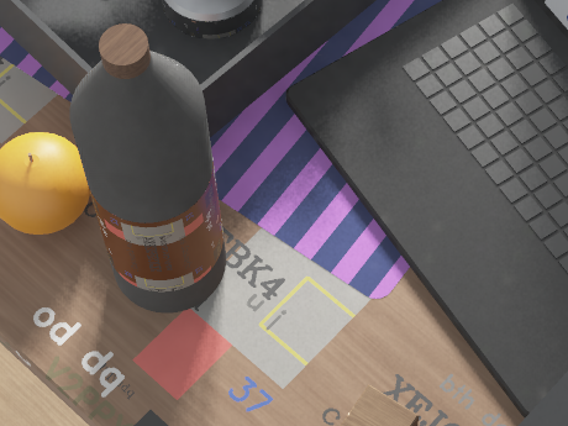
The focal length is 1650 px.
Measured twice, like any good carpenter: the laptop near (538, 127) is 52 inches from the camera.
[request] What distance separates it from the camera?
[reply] 52 inches
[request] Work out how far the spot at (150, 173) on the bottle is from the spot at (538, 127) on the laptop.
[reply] roughly 15.2 inches
